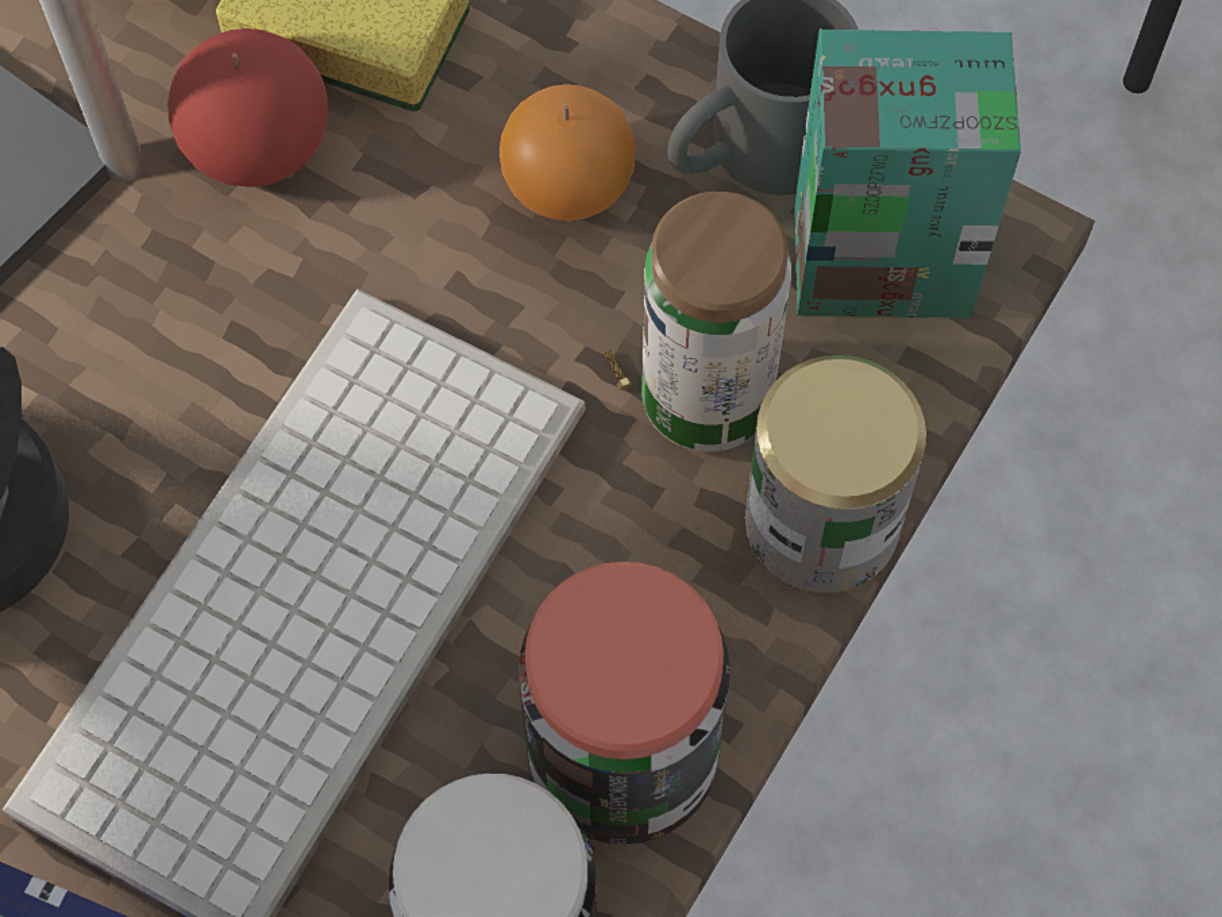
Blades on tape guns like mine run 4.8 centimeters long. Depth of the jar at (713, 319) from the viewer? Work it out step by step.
True size ≈ 6.2 cm
Endpoints: (645, 319), (784, 323)
Apparent size = √((784 − 645)² + (323 − 319)²) = 139 px
Focal length ≈ 2250 px
Distance = focal length × true size ÷ apparent size = 2250 × 6.2 ÷ 139 = 100.4 cm
